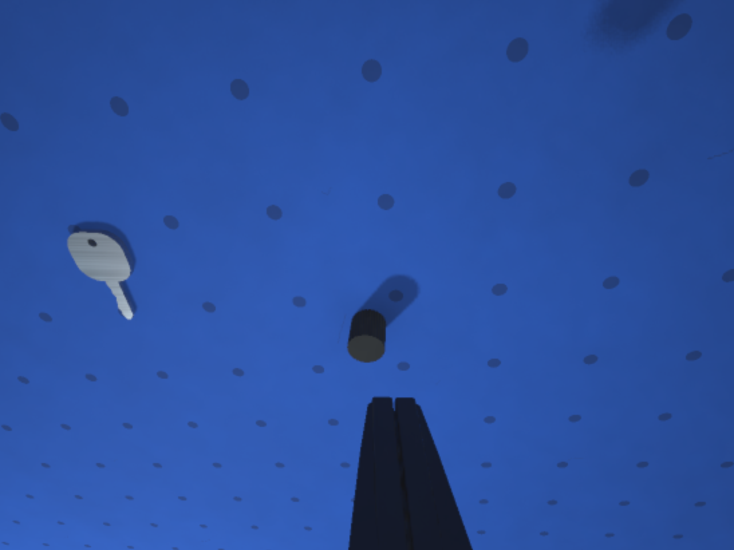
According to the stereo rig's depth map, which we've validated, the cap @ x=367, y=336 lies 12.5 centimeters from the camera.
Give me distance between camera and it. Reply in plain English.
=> 12.5 centimeters.
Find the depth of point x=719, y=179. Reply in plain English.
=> Depth: 10.3 centimeters.
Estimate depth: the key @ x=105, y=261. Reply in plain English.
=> That's 13 centimeters.
